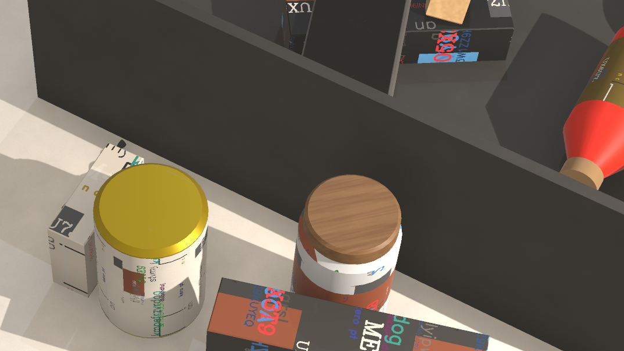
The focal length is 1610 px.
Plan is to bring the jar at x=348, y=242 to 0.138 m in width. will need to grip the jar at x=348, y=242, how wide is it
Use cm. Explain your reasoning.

Depth ≈ 101.5 cm
Edge pixels: (298, 227), (399, 249)
Size in the image = √((399 − 298)² + (249 − 227)²) = 103 px
Physical size = depth × size in the image ÷ focal length = 101.5 × 103 ÷ 1610 = 6.5 cm
